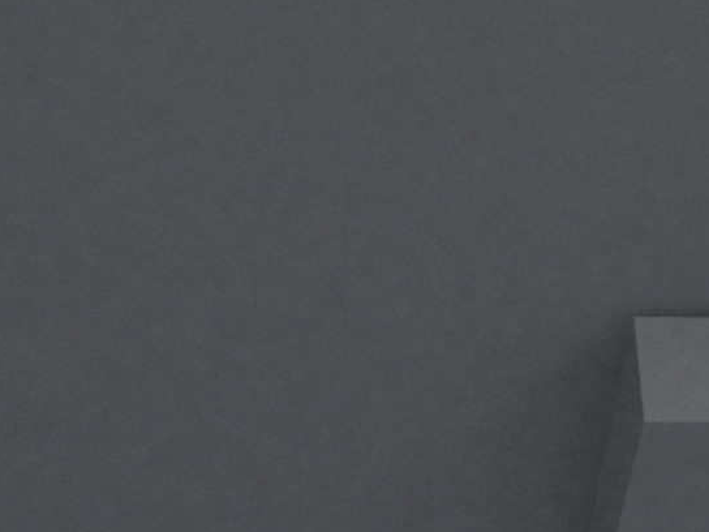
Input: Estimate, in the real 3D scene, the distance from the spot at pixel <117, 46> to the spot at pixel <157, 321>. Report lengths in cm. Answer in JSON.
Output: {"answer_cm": 7.8}
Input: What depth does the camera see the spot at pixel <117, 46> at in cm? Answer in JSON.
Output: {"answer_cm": 21.7}
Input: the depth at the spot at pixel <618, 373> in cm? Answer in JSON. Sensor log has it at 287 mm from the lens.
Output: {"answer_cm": 28.7}
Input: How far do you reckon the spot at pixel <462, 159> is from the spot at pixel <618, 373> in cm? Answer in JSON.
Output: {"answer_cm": 7.8}
